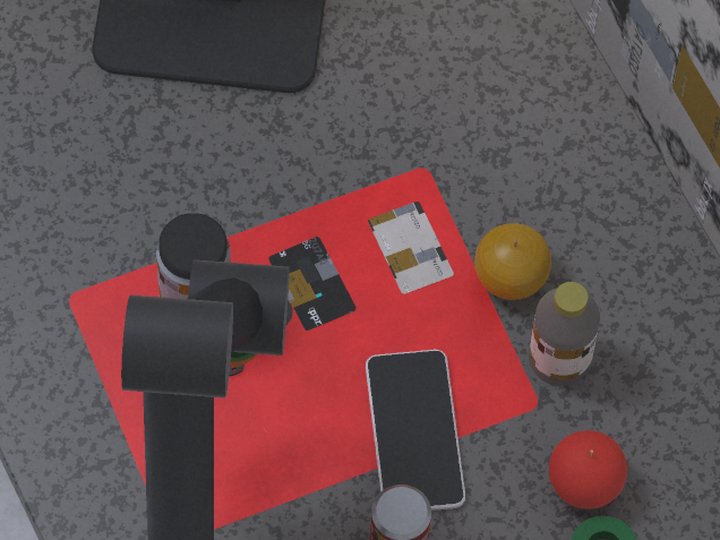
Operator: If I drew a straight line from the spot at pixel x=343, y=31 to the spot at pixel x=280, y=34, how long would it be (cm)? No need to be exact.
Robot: 6 centimetres.
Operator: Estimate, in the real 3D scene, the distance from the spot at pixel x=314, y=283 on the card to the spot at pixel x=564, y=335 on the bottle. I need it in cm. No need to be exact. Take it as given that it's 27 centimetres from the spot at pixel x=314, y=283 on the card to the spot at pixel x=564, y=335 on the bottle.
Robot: 27 centimetres.
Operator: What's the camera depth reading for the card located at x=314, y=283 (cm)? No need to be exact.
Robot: 337 centimetres.
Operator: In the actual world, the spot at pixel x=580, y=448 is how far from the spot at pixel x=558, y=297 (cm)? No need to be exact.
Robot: 14 centimetres.
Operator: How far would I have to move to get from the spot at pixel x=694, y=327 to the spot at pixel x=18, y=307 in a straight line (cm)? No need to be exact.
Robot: 65 centimetres.
